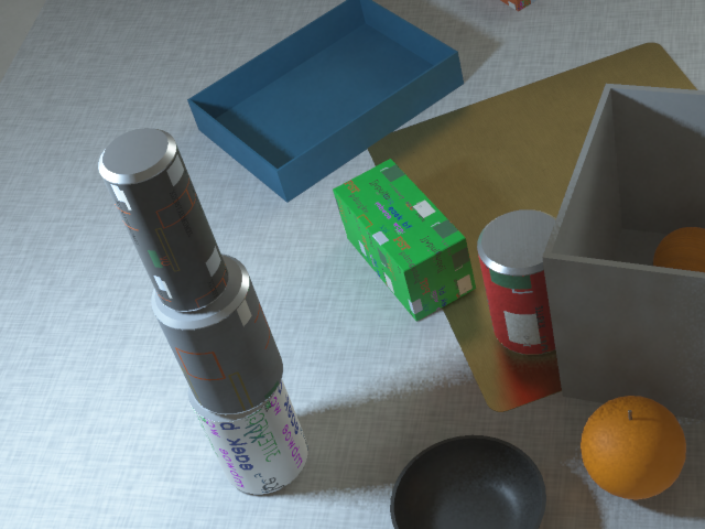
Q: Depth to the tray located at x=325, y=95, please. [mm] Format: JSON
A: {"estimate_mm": 1409}
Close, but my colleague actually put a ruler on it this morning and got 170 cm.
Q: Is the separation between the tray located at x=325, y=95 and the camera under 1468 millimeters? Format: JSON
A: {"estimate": false}
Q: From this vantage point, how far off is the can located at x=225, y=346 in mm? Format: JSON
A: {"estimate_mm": 1121}
